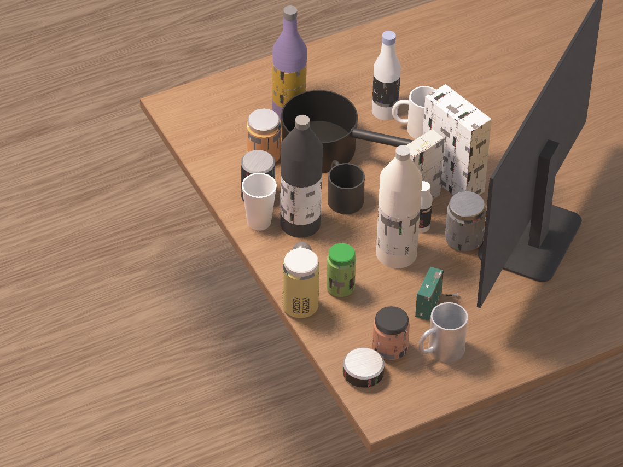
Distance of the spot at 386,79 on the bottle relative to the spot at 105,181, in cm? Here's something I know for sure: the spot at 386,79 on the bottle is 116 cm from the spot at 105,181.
116 cm
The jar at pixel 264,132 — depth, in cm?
513 cm
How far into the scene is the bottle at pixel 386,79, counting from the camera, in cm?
522 cm
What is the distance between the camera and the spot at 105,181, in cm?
613 cm
